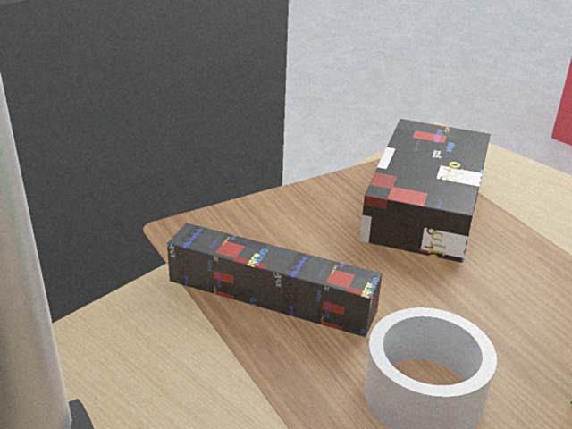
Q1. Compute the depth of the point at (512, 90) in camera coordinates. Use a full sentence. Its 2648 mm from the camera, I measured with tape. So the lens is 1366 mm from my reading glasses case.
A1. The camera sees the point at (512, 90) at a depth of 2648 mm.

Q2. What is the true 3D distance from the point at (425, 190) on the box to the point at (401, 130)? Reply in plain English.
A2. Straight-line distance, the point at (425, 190) on the box to the point at (401, 130): 109 mm.

